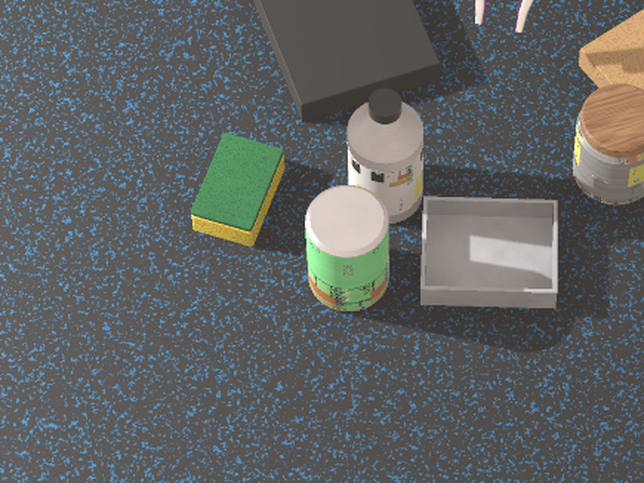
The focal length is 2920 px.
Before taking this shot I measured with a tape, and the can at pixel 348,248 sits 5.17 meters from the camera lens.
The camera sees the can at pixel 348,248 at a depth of 5.17 meters.
